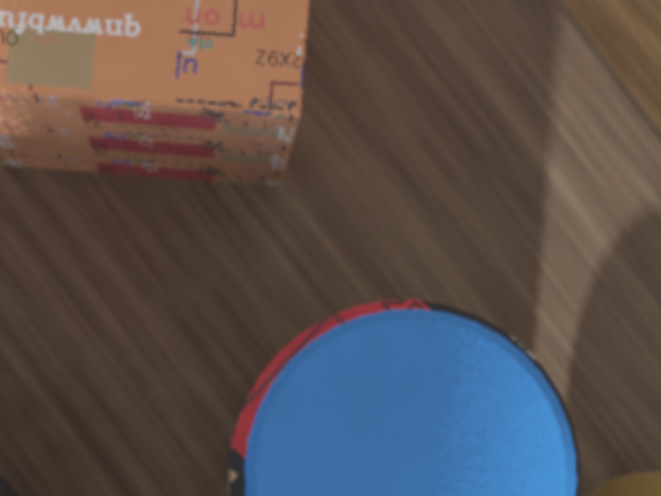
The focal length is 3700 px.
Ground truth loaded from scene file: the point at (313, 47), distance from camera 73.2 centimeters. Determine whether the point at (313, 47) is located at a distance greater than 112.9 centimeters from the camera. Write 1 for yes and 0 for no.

0

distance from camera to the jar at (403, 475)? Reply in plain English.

Measured from the camera, the jar at (403, 475) is 60.1 centimeters away.

